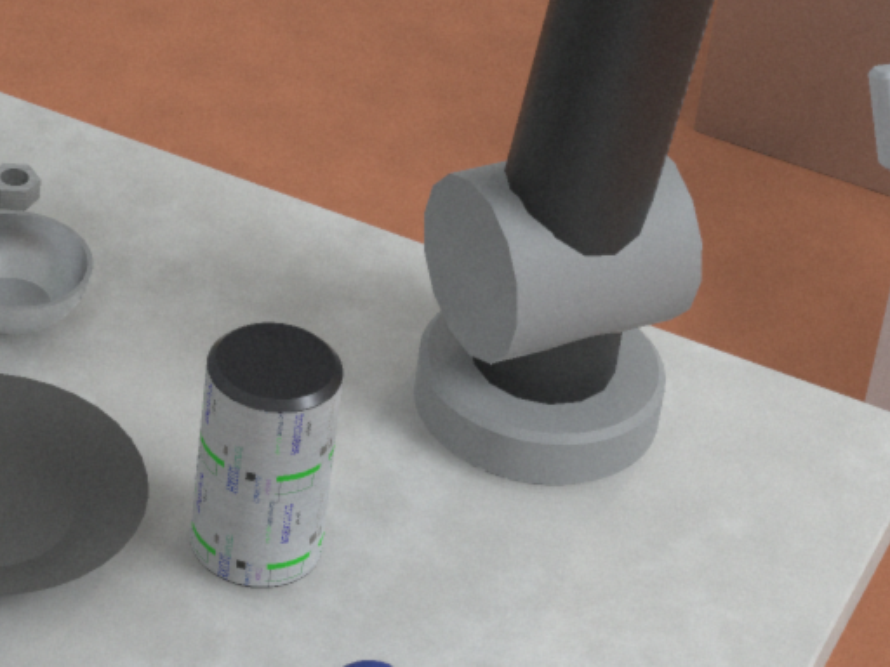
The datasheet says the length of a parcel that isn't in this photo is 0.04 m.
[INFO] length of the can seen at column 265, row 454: 0.13 m
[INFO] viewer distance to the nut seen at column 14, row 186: 2.04 m
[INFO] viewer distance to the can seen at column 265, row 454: 1.74 m
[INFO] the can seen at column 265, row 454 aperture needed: 0.06 m
